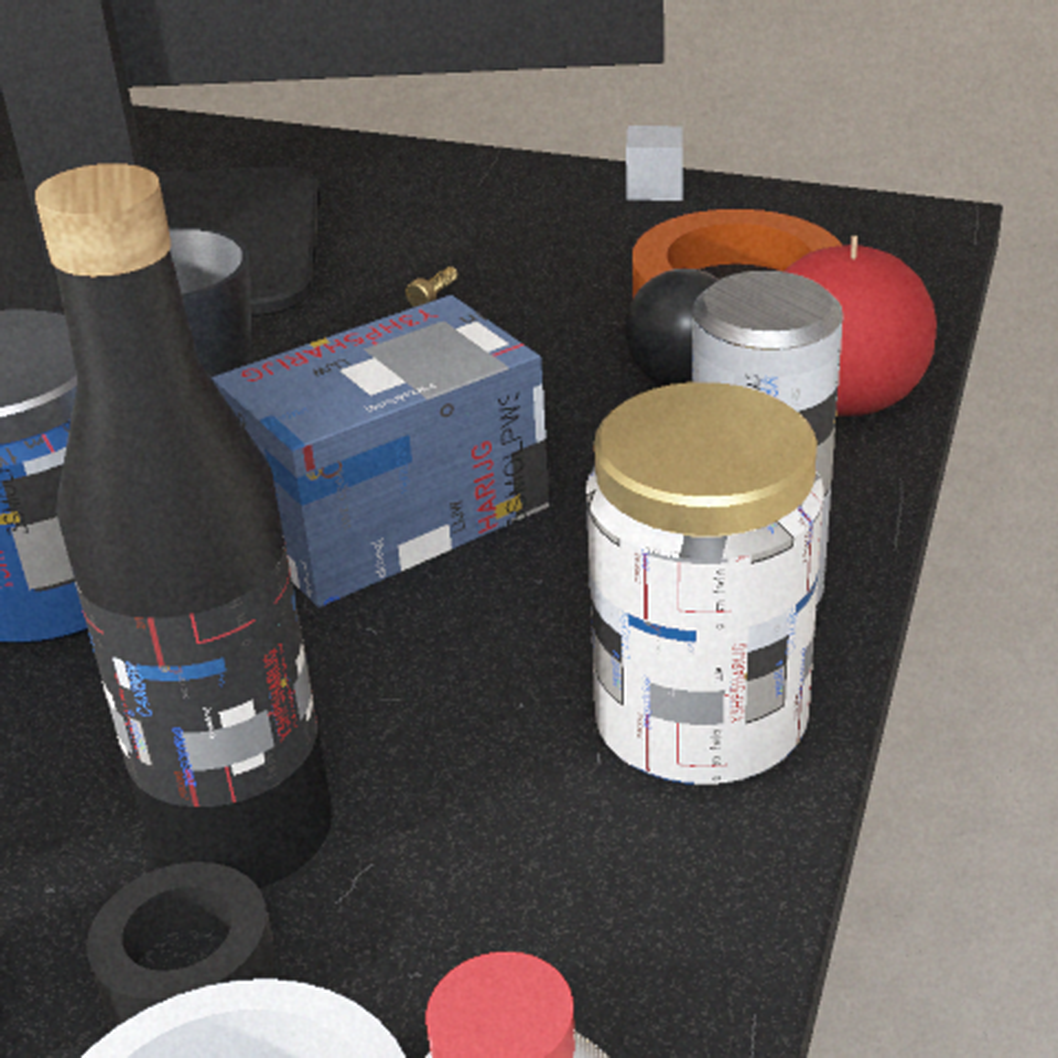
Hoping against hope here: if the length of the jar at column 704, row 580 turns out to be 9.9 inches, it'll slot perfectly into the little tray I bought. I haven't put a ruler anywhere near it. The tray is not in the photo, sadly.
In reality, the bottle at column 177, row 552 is 2.2 inches wide.
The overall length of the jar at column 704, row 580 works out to 5.4 inches.
